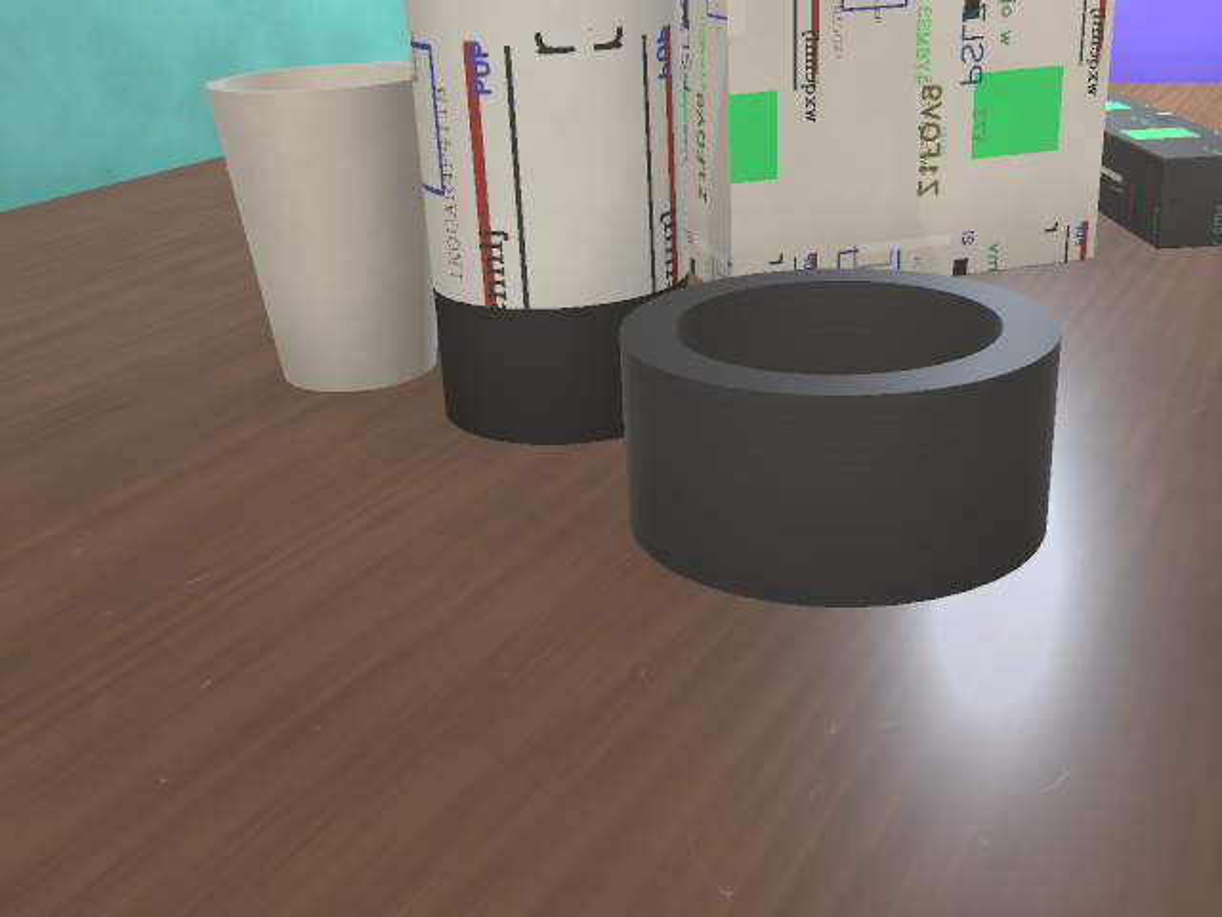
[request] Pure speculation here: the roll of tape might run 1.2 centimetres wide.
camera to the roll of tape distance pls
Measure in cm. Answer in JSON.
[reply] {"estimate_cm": 28}
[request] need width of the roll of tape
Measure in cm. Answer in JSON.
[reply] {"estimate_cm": 9.5}
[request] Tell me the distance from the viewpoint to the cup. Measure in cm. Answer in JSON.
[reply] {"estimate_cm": 41.6}
